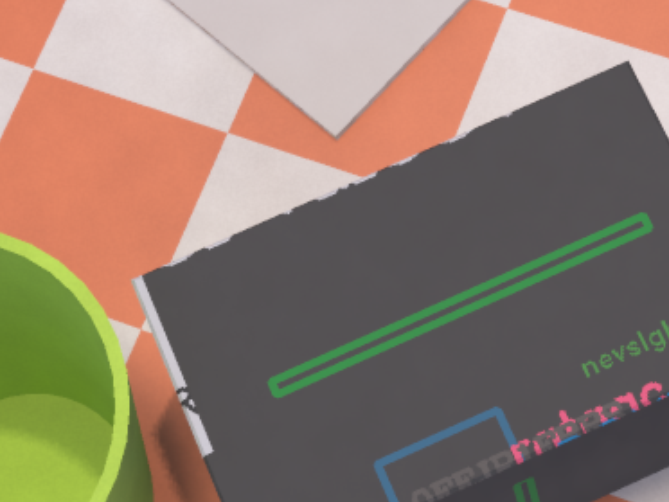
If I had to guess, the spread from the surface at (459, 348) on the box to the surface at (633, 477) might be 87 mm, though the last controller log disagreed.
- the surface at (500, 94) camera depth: 556 mm.
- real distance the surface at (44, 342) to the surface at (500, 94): 130 mm.
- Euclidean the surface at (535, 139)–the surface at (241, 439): 90 mm.
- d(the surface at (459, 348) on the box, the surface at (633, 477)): 69 mm.
